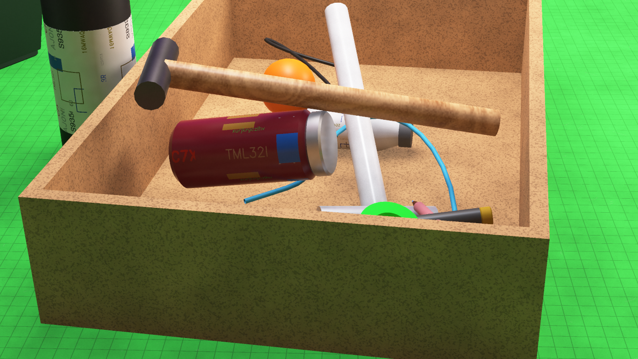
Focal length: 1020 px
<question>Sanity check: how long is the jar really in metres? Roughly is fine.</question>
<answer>I'd say 0.16 meters.</answer>
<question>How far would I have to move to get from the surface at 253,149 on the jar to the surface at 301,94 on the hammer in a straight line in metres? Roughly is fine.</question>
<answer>Roughly 0.07 meters in a straight line.</answer>
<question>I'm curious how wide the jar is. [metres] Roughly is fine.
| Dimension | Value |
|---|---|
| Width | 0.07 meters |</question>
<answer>0.07 meters wide.</answer>
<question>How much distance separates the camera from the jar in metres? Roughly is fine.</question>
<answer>1.01 meters from the camera.</answer>
